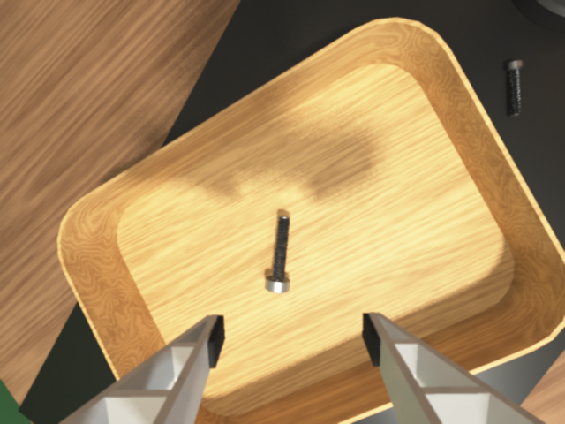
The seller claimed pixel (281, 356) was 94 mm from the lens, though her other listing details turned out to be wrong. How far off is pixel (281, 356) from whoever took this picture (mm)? ~265 mm
